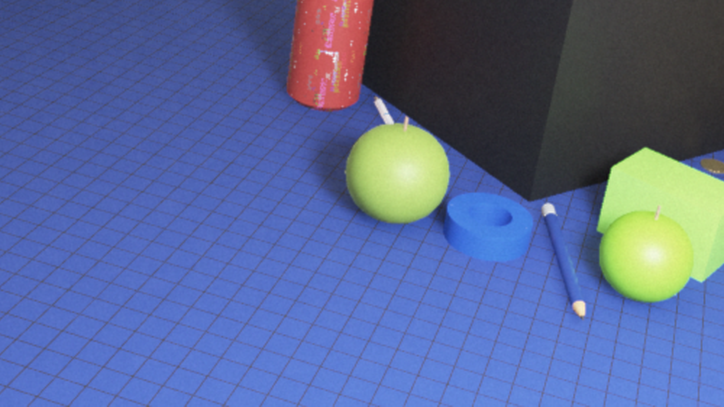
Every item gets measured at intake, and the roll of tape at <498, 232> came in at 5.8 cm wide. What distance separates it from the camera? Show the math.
Real size ≈ 5.8 cm, as given
Endpoints: (446, 218), (528, 235)
Apparent size = √((528 - 446)² + (235 - 218)²) = 84 px
Focal length ≈ 1140 px
Distance from the camera = focal length × real size / apparent size = 1140 × 5.8 / 84 = 78.7 cm
